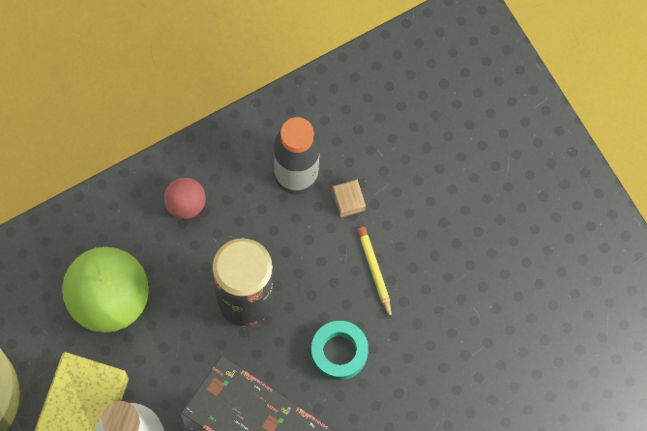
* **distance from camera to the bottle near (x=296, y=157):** 5.5 feet
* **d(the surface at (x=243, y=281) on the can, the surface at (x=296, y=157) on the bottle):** 0.5 feet
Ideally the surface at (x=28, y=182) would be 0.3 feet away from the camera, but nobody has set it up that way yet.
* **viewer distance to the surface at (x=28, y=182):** 8 feet
